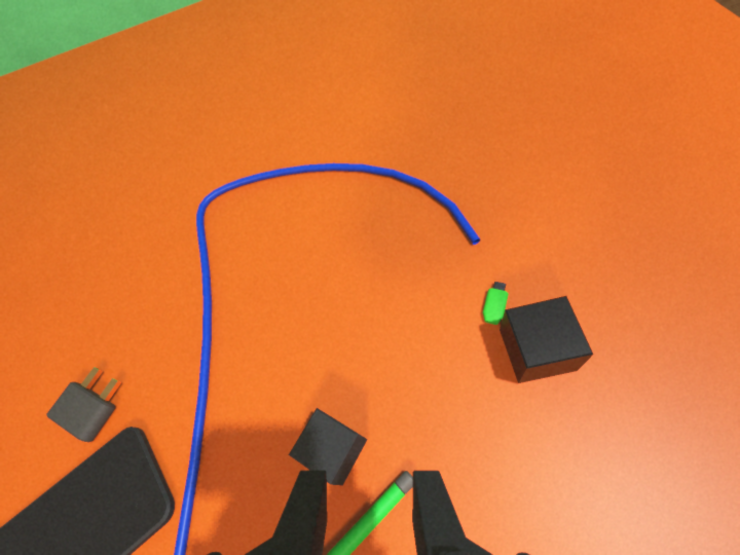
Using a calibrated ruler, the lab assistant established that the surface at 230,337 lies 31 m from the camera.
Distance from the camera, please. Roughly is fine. That 31 m doesn't fit this picture. I'd estimate 31 cm.
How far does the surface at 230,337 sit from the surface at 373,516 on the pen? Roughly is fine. about 17 cm
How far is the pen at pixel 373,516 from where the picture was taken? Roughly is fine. about 23 cm
